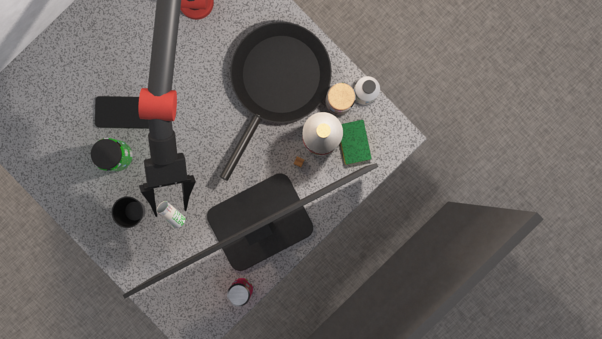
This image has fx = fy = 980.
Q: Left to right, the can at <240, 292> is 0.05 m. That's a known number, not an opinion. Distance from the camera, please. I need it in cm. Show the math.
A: True size = 5.0 cm, as given
Edge pixels: (229, 287), (250, 297)
Size in pixels = √((250 - 229)² + (297 - 287)²) = 23 px
Distance from the camera = focal length · true size / size in pixels = 980 · 5.0 / 23 = 213.0 cm
